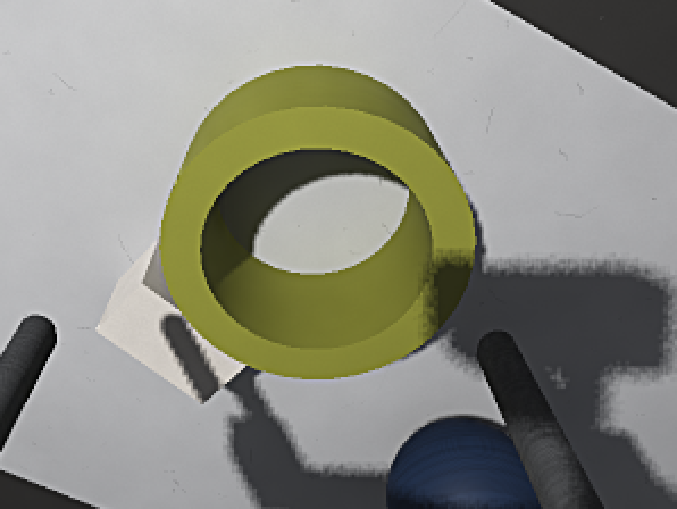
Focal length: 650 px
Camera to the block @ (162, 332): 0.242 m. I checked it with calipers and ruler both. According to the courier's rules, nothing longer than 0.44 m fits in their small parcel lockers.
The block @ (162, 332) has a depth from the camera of 0.242 m.
